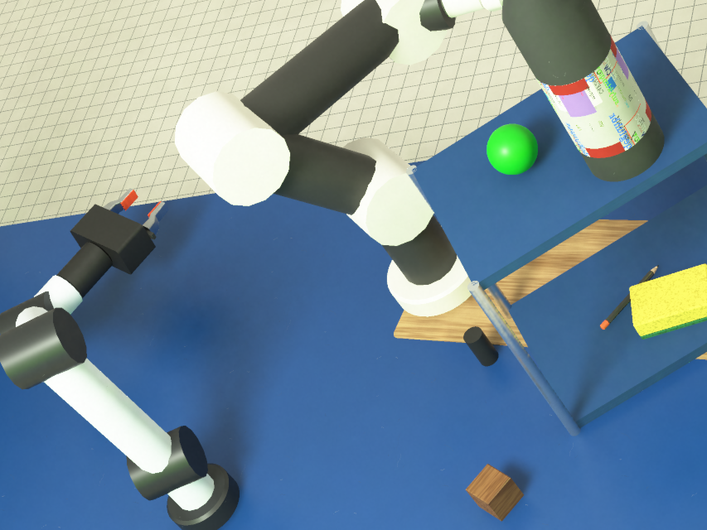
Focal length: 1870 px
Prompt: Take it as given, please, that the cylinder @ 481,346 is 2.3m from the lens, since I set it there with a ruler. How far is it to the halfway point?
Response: 1.15m

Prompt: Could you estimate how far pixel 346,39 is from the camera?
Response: 2.31m

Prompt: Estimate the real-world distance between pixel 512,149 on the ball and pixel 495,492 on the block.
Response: 0.4m

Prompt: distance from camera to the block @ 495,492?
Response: 2.14m

